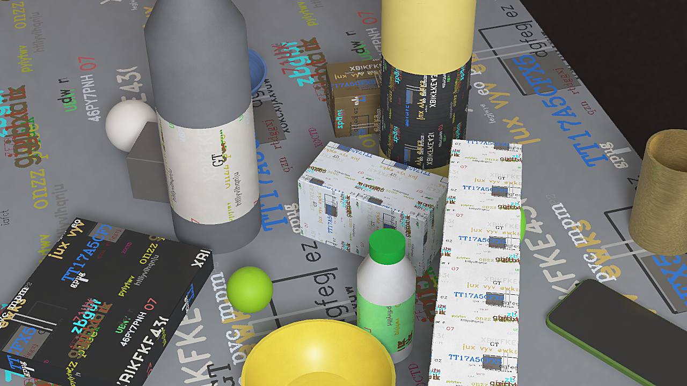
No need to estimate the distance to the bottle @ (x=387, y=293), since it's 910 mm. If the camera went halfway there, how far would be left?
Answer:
455 mm.
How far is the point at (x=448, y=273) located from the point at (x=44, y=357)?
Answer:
377 mm.
